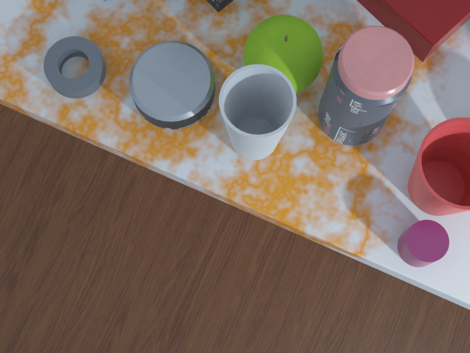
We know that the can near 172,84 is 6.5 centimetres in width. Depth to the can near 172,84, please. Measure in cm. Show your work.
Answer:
Actual size = 6.5 cm (from the question)
Endpoints: (129, 88), (214, 81)
Apparent size = sqrt((214 - 129)**2 + (88 - 81)**2) = 85 px
Focal length ~ 740 px
Distance = focal length * actual size / apparent size = 740 * 6.5 / 85 = 56.6 cm
